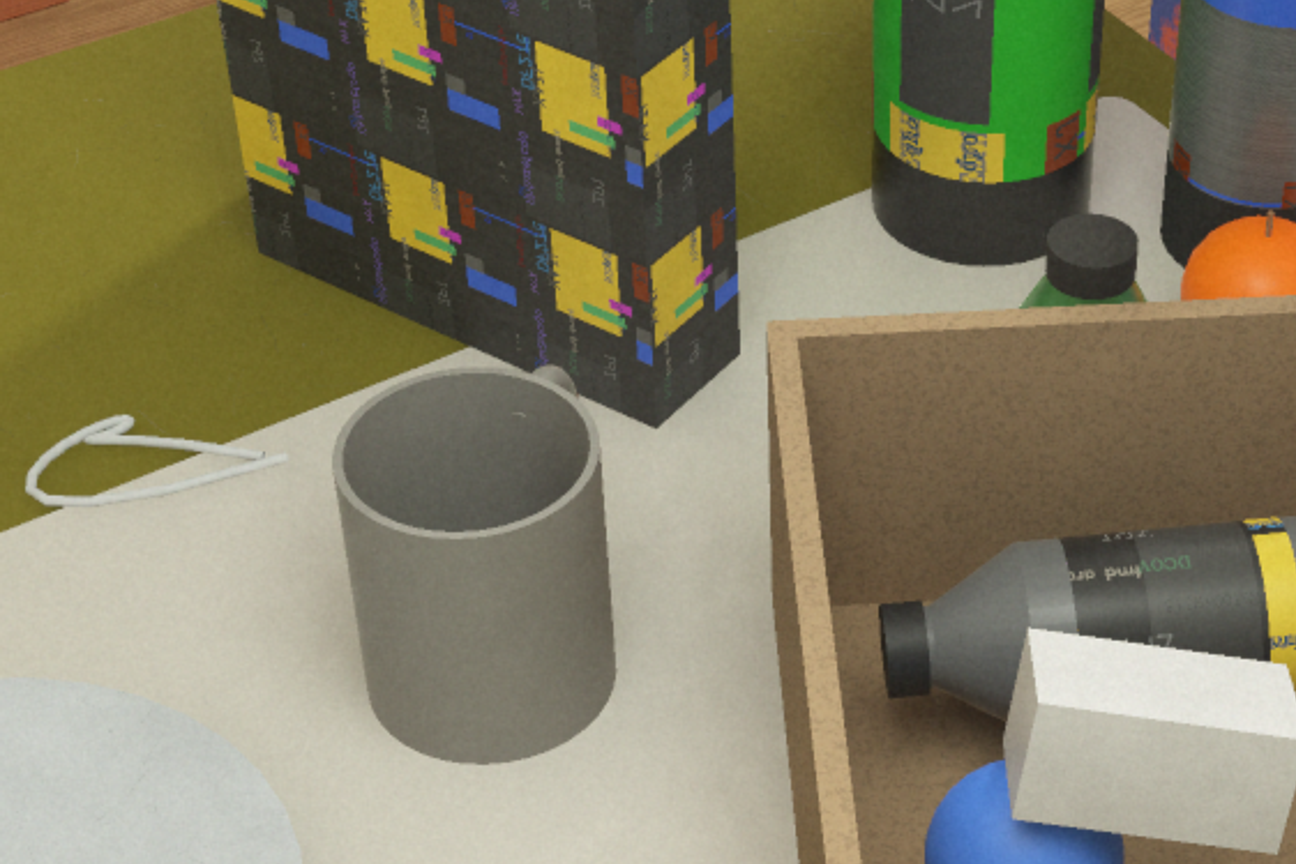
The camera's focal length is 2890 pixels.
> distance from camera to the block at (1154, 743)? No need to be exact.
77 cm
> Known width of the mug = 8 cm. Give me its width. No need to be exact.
8 cm
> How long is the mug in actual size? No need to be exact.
13 cm
